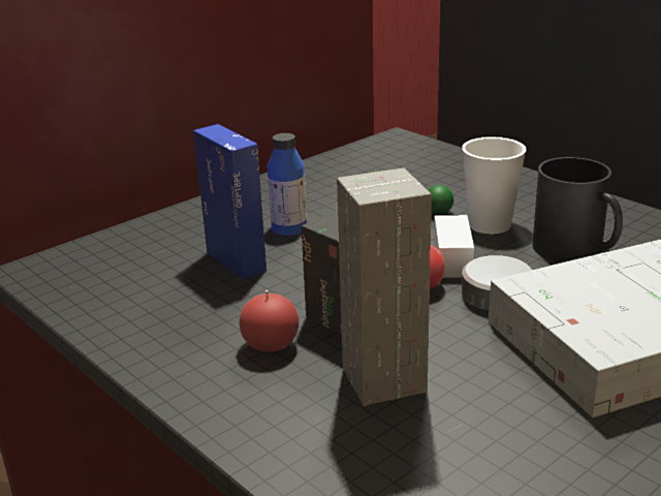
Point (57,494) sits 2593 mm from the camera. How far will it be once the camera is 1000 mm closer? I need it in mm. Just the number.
1593

